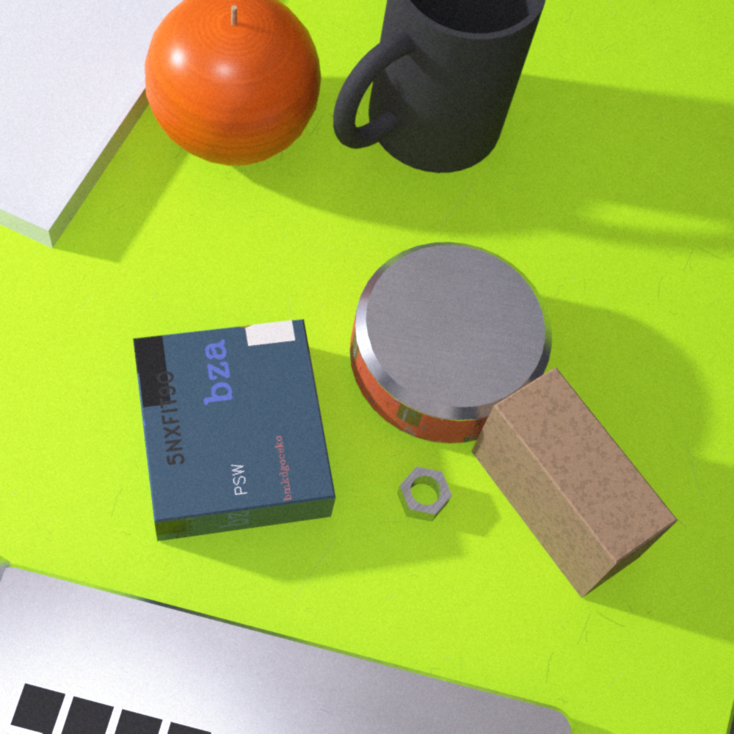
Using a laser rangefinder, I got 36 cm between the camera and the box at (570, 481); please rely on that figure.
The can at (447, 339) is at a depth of 39 cm.
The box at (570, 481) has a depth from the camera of 36 cm.
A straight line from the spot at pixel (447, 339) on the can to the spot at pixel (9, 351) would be 14 cm long.
